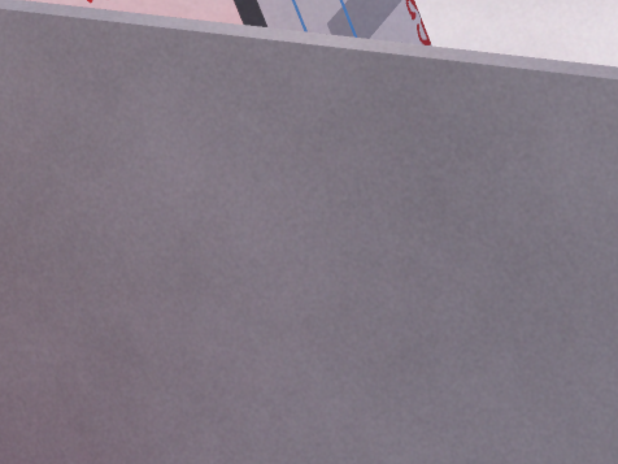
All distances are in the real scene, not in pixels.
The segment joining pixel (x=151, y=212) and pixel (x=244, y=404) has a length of 3.7 cm.
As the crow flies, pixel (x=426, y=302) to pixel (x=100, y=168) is 6.6 cm.
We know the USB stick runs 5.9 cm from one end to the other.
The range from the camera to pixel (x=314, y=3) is 58.2 cm.
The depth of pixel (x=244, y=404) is 50.5 cm.
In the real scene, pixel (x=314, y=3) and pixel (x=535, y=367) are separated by 13.3 cm, point to point.
